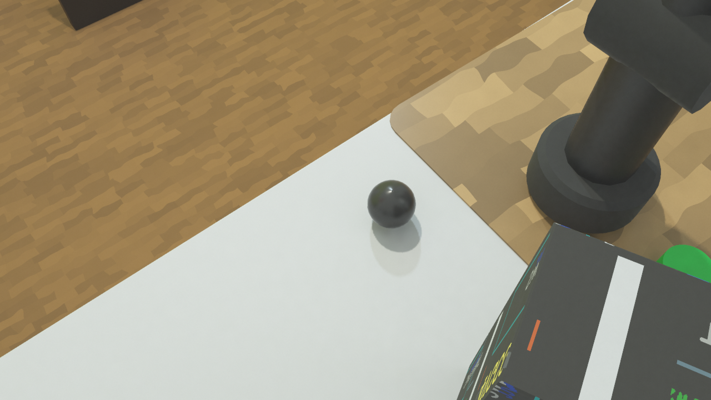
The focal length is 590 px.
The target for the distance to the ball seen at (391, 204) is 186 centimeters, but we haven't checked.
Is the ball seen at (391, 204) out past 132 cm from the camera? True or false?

False

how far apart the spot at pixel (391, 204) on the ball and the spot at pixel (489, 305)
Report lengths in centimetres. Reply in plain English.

My estimate is 8.2 cm.

